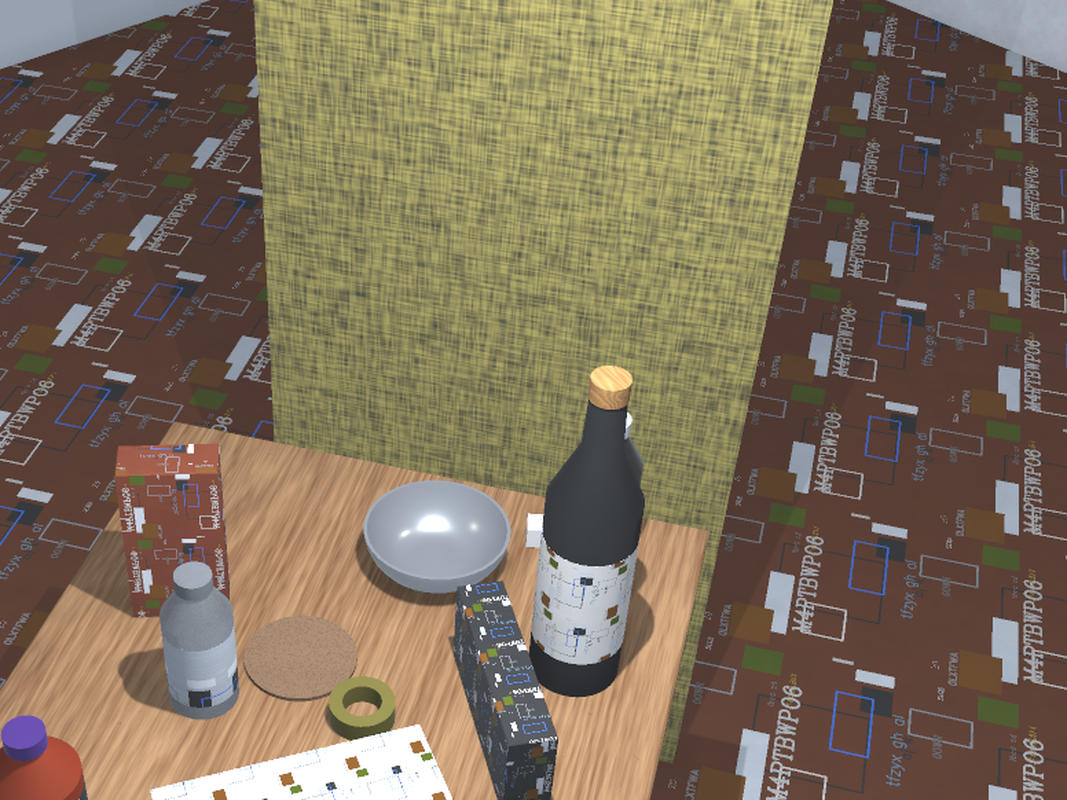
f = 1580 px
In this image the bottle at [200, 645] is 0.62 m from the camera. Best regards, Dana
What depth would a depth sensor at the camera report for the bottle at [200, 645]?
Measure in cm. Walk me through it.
Distance ~ 62.0 cm (from the question)
So the depth is 62.0 cm.
